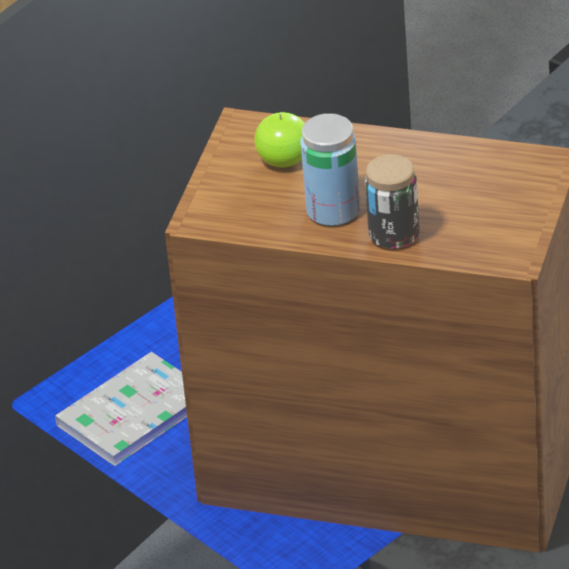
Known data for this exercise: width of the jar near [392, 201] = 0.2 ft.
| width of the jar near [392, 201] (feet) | 0.2 |
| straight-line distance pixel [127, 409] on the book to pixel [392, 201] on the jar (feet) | 2.2 |
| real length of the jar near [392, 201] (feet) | 0.4 |
